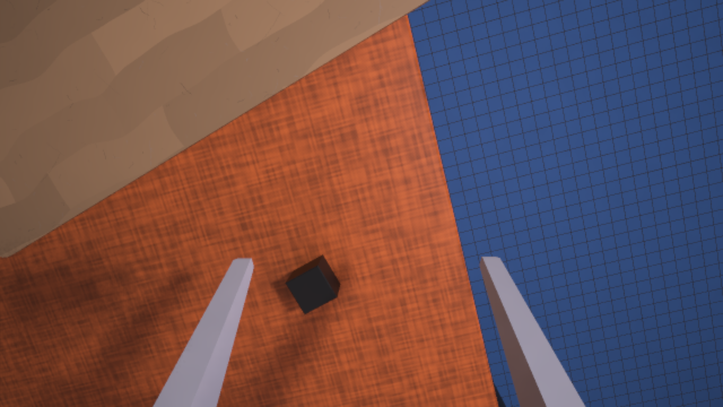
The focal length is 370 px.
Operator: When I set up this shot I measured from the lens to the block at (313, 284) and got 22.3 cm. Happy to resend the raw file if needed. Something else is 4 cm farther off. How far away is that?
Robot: 26.3 cm
